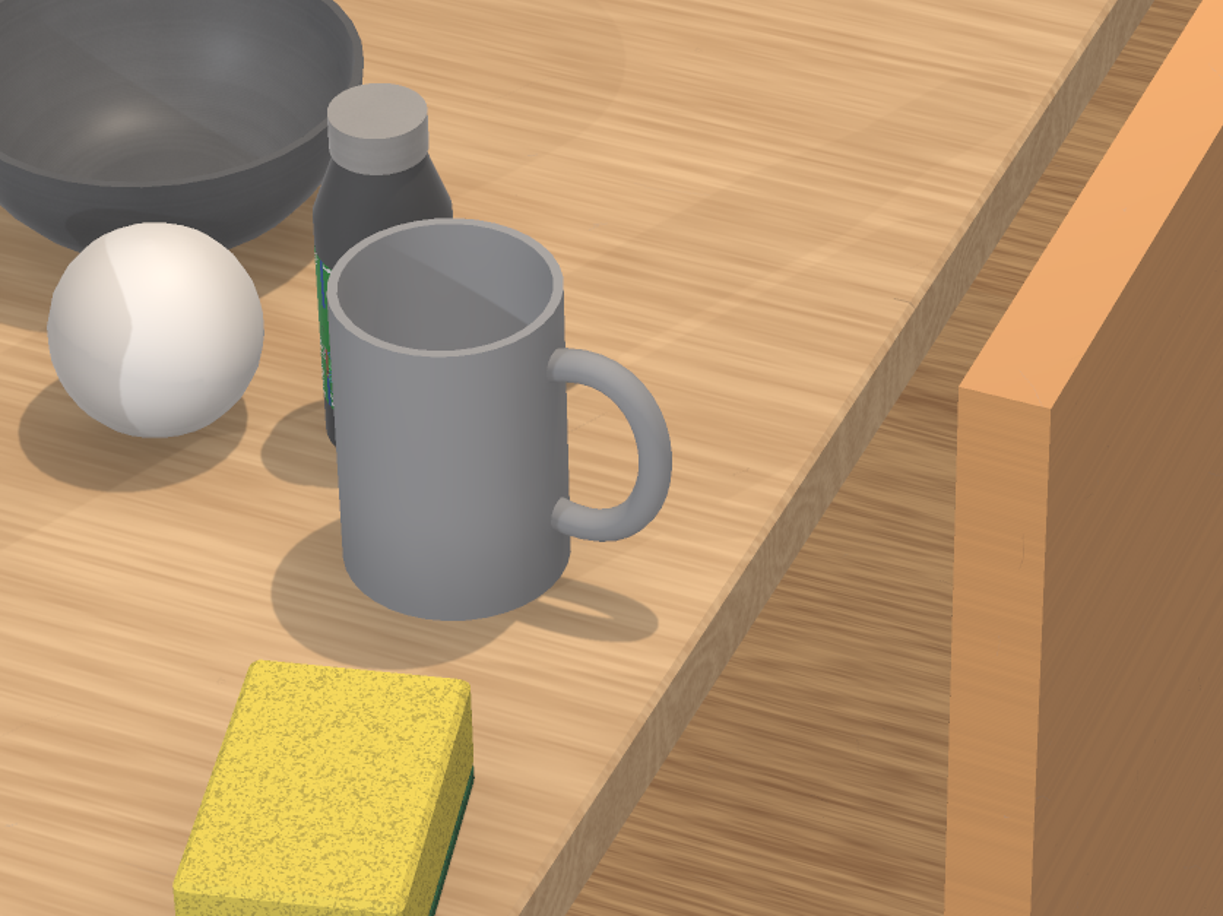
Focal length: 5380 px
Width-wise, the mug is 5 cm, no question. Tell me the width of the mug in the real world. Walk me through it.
True size = 5.0 cm (as stated)
No estimate is needed, so the answer is 5.0 cm.
